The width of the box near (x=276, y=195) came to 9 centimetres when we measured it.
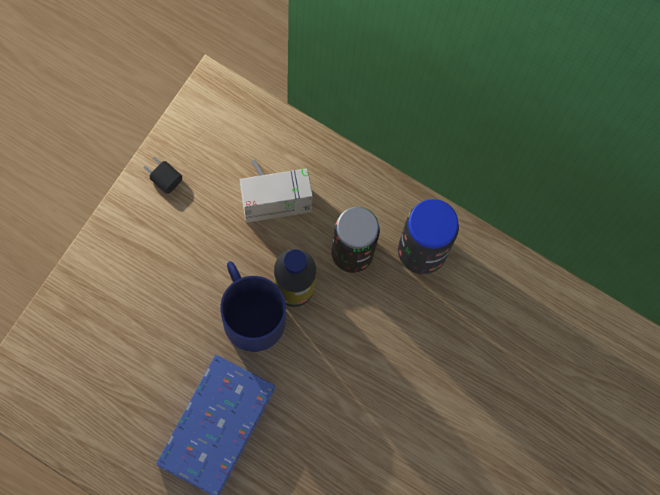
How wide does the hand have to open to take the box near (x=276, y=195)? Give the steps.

True size ≈ 9.0 cm (your figure)
There's nothing to calculate: the width is 9.0 cm.
